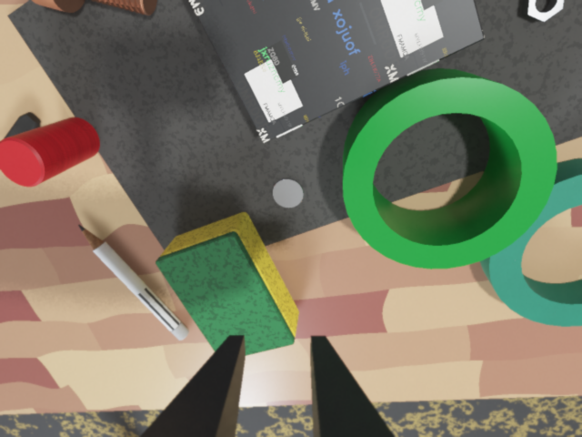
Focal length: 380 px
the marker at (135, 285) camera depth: 314 millimeters
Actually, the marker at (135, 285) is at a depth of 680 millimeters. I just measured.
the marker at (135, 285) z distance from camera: 680 millimeters
